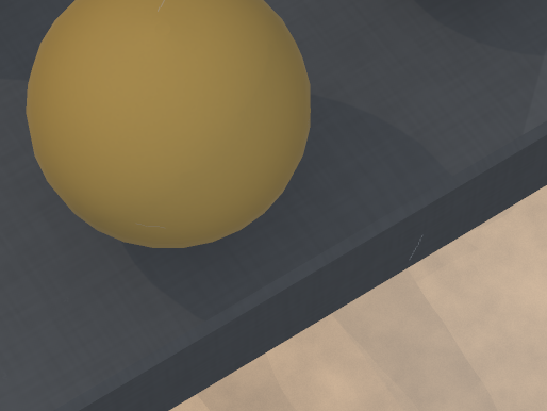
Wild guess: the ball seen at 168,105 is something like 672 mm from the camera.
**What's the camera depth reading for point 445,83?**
roughly 455 mm

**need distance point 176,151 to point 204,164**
roughly 6 mm

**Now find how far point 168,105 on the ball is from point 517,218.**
roughly 1077 mm

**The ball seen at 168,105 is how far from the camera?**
roughly 390 mm

